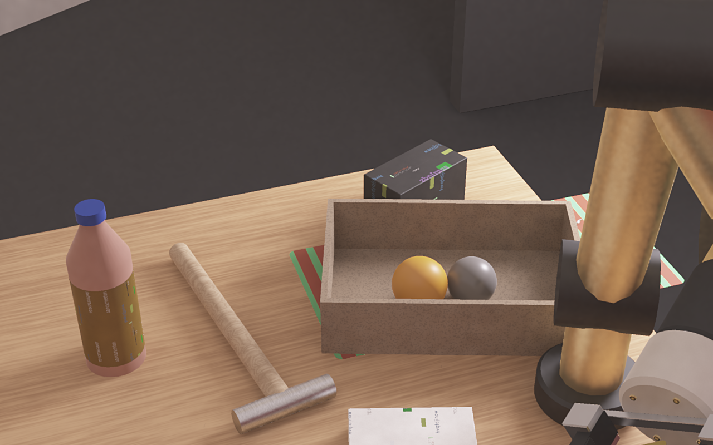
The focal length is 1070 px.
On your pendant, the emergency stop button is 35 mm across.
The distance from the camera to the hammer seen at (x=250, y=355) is 1168 mm.
